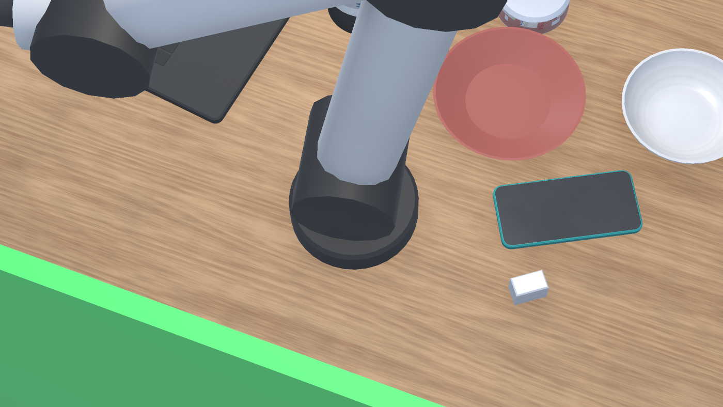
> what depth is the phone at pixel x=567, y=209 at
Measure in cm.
147.5 centimetres.
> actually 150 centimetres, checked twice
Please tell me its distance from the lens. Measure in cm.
150 centimetres.
